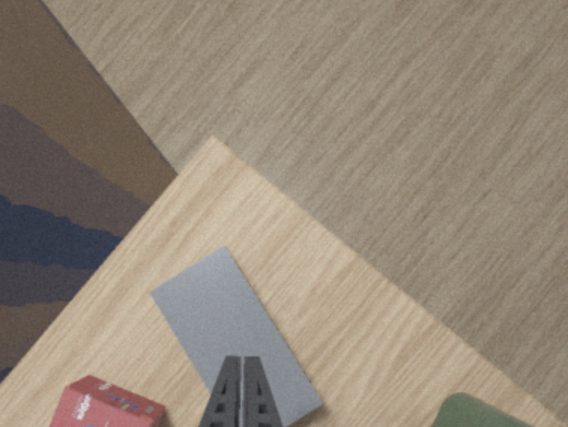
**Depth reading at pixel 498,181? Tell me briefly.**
118.5 cm.

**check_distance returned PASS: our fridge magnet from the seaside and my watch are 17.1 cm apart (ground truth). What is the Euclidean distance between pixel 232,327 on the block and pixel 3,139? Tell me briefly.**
36.1 cm

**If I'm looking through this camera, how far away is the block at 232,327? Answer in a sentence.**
Its depth is about 24.2 cm.

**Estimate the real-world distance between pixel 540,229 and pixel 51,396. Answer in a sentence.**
They're about 121.3 cm apart.

